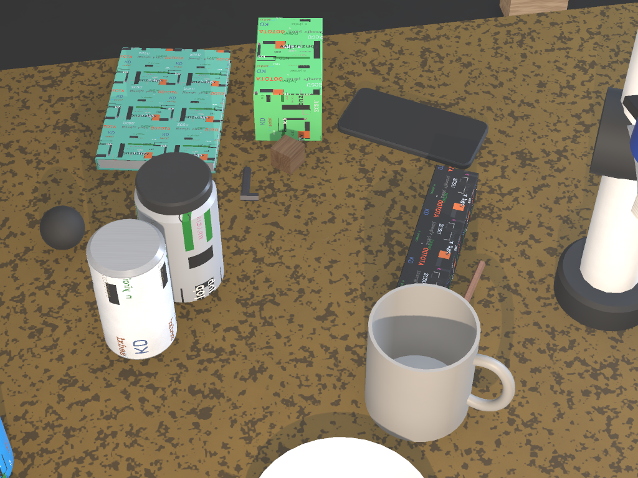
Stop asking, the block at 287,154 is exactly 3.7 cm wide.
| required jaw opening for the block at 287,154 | 3.7 cm |
